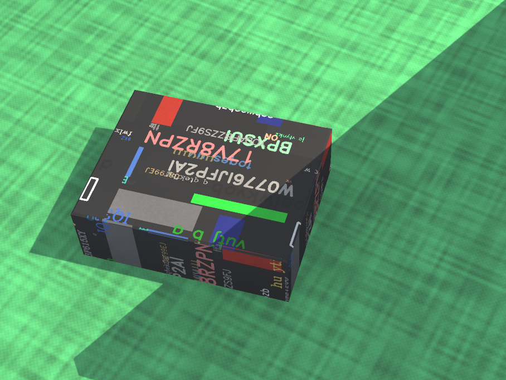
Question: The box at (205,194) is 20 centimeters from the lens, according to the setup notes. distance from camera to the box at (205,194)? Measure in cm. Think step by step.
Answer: Distance = 20.0 cm (given)
There's nothing to calculate: the depth is 20.0 cm.
